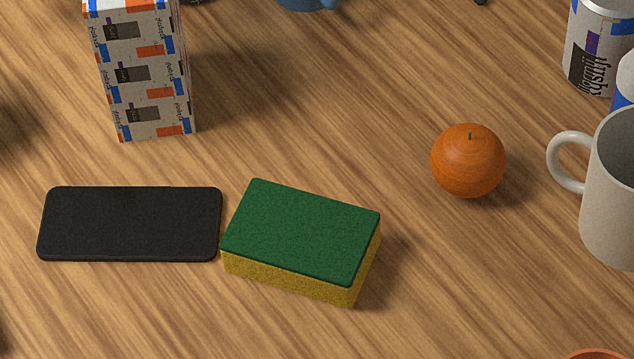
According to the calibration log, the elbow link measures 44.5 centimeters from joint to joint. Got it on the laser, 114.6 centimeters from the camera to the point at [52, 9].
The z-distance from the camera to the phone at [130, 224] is 100.1 centimeters.
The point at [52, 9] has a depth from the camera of 114.6 centimeters.
